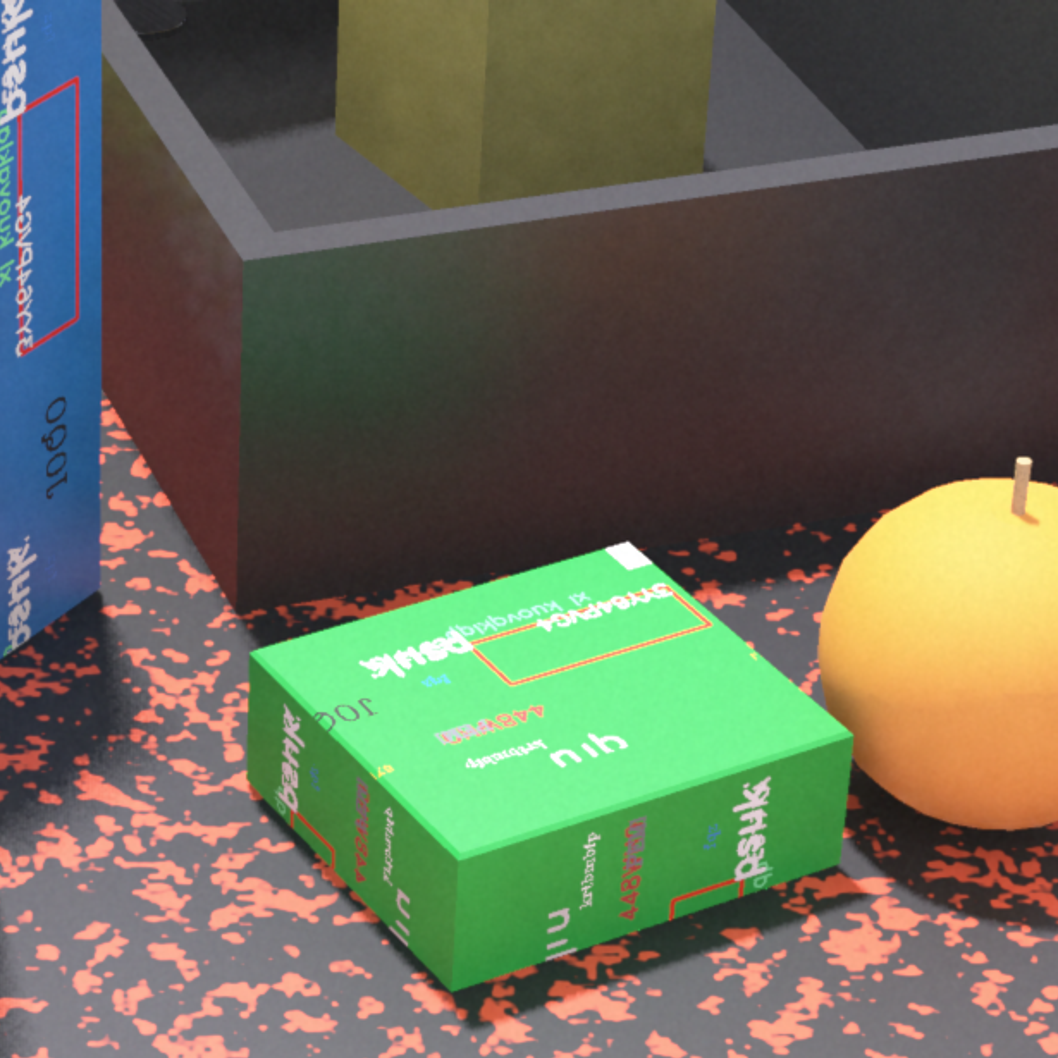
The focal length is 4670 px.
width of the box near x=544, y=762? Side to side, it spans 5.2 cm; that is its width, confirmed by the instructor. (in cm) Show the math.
Physical size: about 5.2 cm (your figure)
No estimate is needed, so the answer is 5.2 cm.
